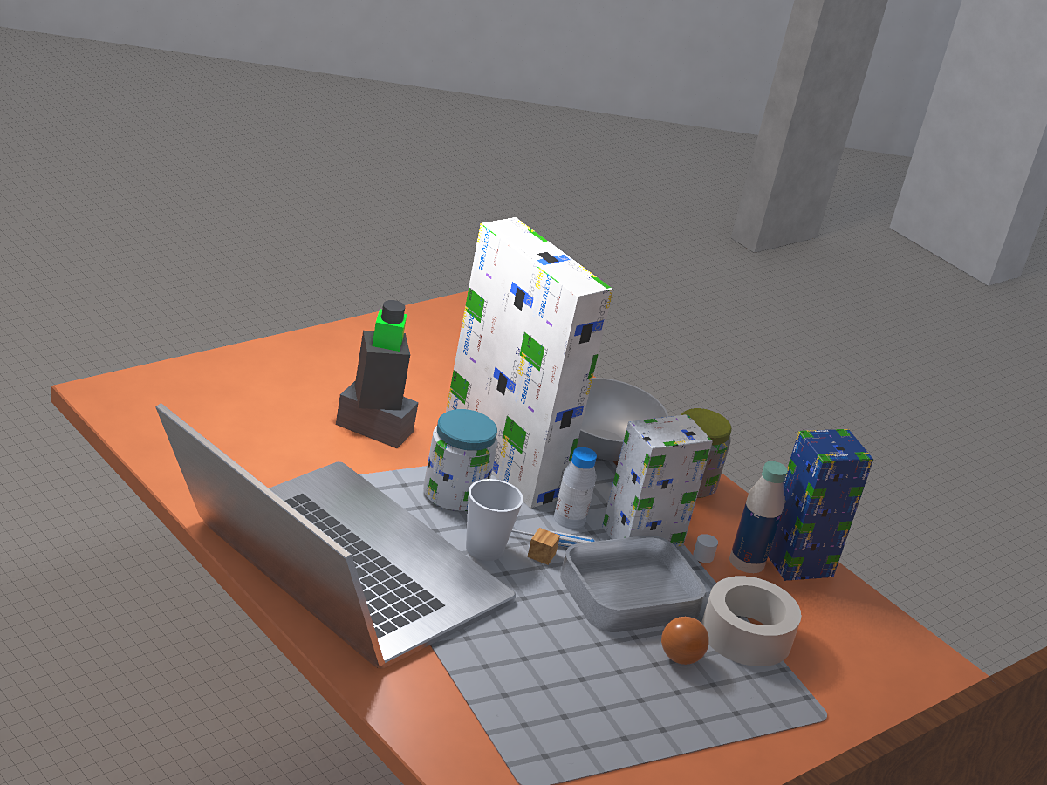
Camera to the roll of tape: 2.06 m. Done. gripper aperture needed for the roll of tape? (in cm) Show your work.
Distance from the camera ≈ 206.0 cm (as stated)
Opposite edges: (706, 606), (795, 636)
Apparent size = √((795 - 706)² + (636 - 606)²) = 94 px
Focal length ≈ 1750 px
Physical size = distance from the camera × apparent size / focal length = 206.0 × 94 / 1750 = 11.1 cm
